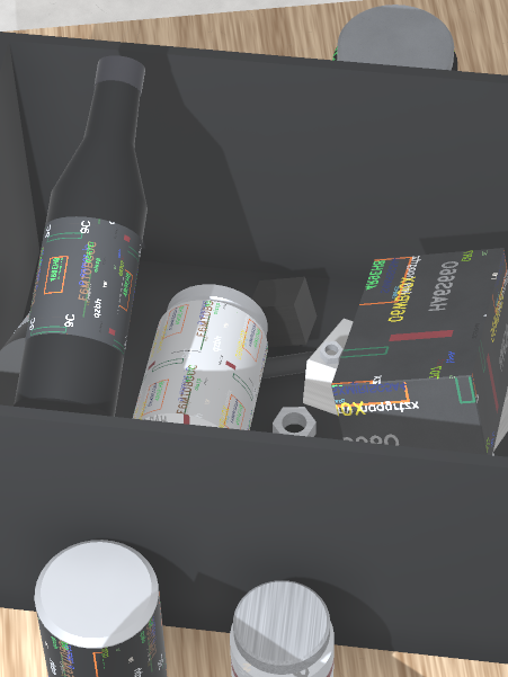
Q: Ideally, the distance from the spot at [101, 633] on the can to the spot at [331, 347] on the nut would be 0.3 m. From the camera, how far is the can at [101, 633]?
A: Roughly 1.35 m
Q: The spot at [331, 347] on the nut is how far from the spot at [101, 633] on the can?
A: Roughly 0.25 m
